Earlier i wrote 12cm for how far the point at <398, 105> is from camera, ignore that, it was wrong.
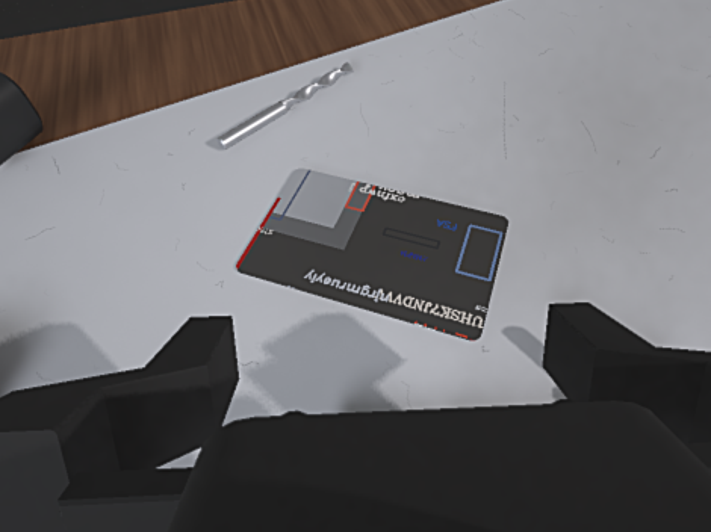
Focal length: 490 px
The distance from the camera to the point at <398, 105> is 22.3cm.
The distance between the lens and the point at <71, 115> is 22.8cm.
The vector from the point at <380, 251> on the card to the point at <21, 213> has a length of 13.8cm.
